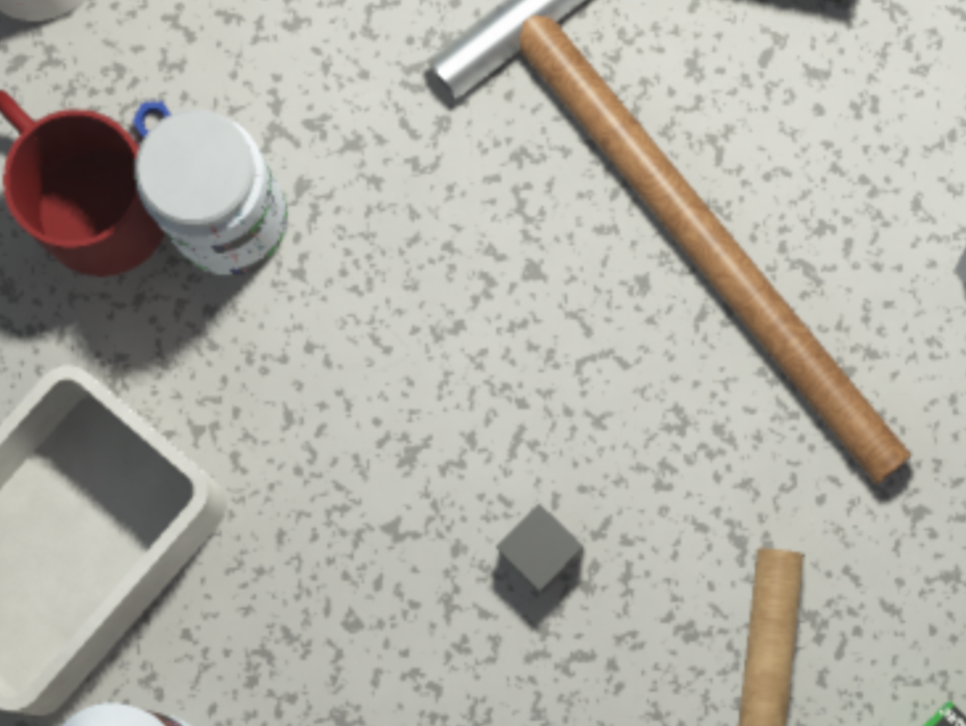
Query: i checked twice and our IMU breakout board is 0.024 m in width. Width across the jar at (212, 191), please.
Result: 0.06 m
